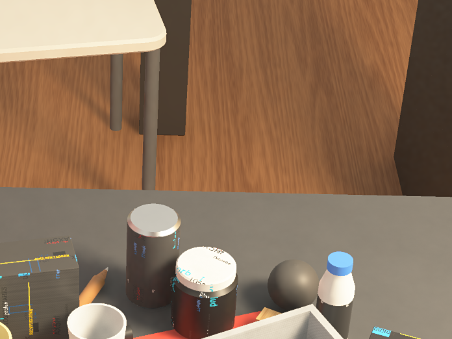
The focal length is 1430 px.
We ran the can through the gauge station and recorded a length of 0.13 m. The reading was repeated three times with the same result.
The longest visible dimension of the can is 0.13 m.
